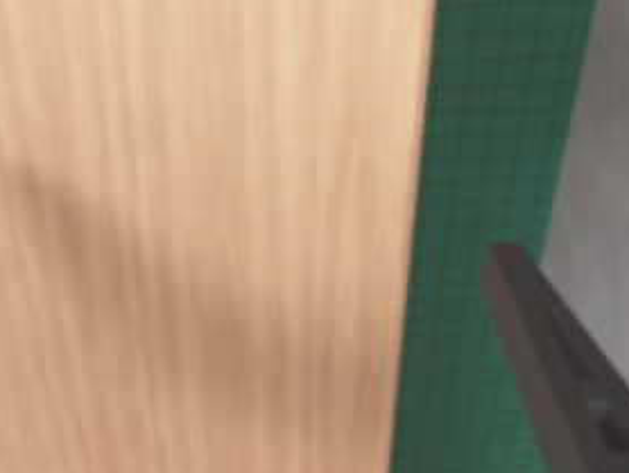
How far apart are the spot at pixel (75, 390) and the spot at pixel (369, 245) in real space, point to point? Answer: 7.9 cm
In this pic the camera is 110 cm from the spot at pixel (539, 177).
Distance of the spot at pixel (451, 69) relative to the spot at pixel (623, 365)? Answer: 34.1 cm
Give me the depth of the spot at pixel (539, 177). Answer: 110 cm
